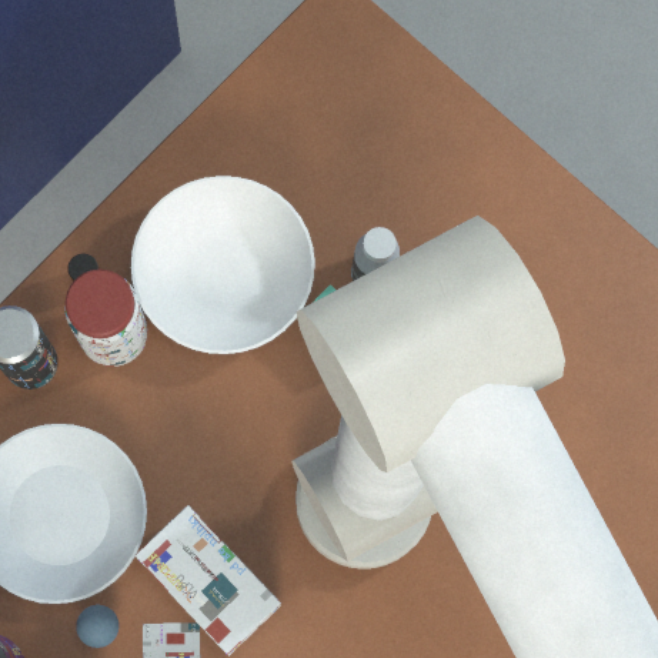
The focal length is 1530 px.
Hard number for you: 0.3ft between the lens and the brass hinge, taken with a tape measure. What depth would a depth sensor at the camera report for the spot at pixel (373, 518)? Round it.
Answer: 4ft
